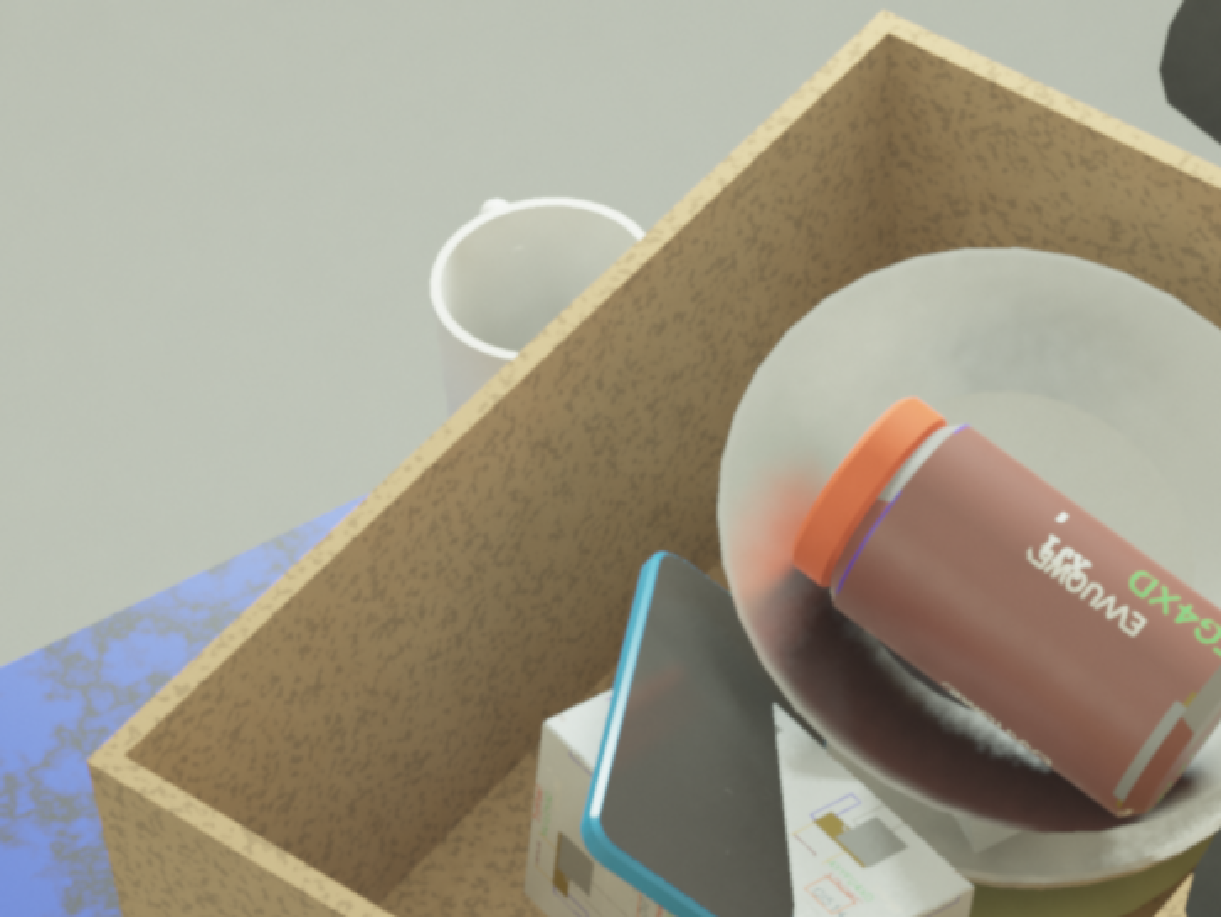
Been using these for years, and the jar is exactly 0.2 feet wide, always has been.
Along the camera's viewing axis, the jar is 4.4 feet out.
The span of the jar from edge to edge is 0.2 feet.
